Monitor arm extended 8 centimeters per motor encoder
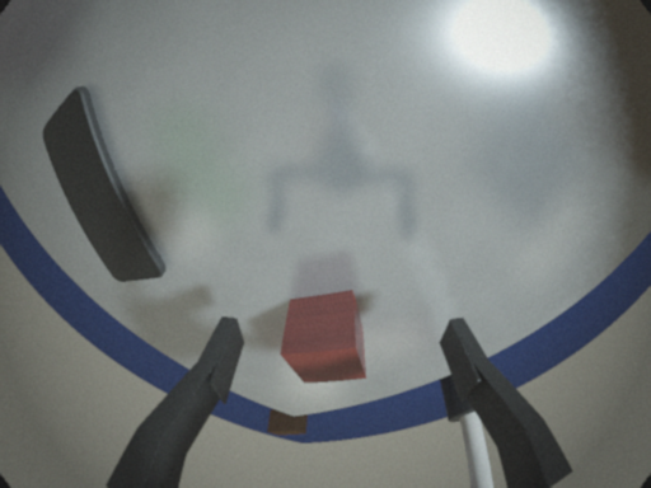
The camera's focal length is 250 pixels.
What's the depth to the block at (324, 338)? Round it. Approximately 14 centimeters.
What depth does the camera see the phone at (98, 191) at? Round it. Approximately 12 centimeters.
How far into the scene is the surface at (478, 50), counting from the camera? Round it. Approximately 8 centimeters.
